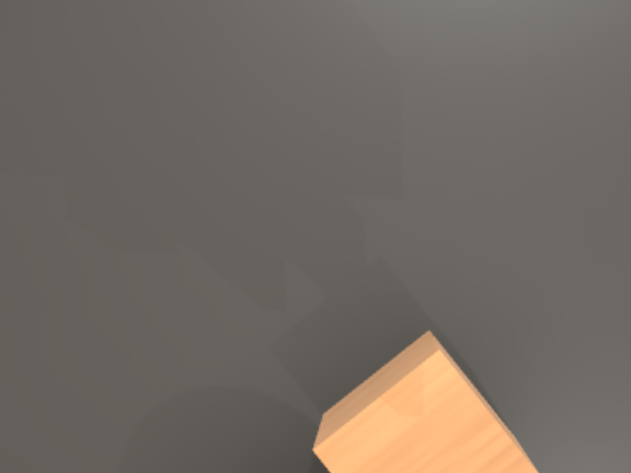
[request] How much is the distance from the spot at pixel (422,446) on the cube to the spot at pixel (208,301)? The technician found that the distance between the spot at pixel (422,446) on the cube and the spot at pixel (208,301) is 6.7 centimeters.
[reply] 6.7 centimeters
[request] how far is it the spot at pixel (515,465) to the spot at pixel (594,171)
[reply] 7.5 centimeters
